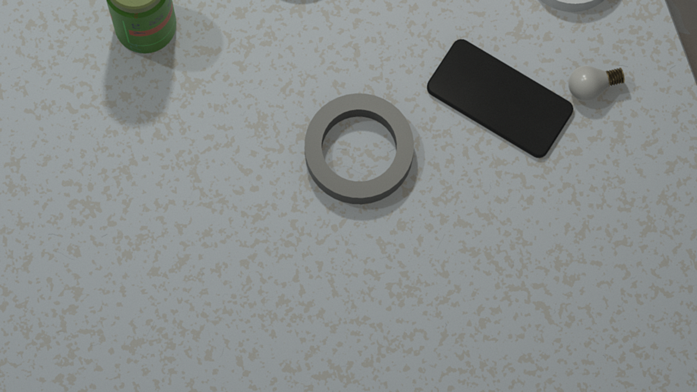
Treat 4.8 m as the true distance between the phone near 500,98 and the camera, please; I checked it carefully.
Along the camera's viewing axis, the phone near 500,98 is 4.8 m out.
